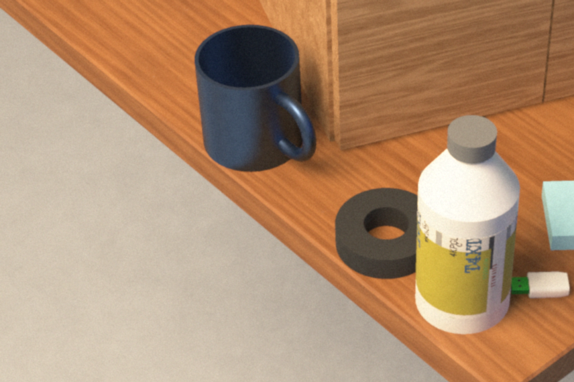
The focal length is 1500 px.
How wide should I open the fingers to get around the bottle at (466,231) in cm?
~6.2 cm
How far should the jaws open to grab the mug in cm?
~7.5 cm
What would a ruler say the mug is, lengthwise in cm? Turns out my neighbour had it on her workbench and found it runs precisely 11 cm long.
11 cm
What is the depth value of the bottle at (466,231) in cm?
~94.4 cm
